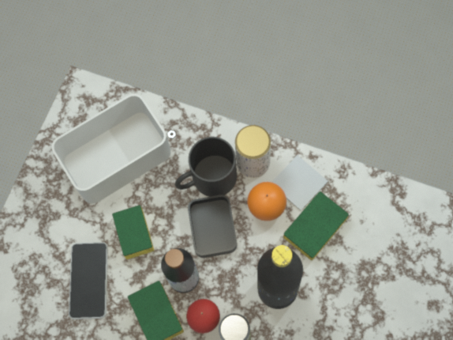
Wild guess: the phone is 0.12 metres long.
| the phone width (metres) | 0.07 |
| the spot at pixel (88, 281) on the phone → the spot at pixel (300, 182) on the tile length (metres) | 0.44 |
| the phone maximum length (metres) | 0.14 |
